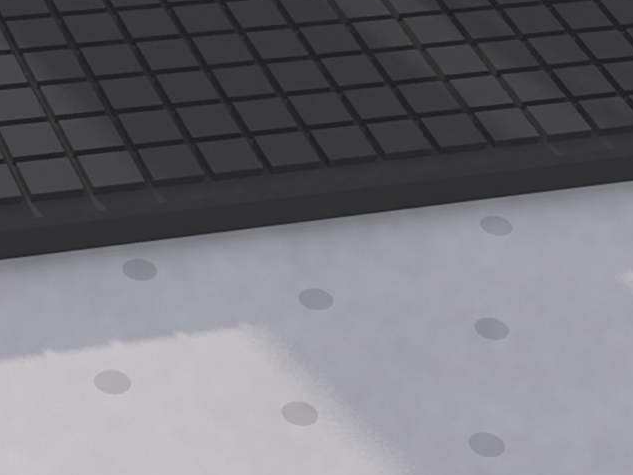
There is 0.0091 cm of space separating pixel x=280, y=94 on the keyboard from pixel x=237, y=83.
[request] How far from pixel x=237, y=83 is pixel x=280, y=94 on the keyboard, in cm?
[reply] I think there's been a mix-up: it looks like 1.4 cm, not 0.0091 cm.
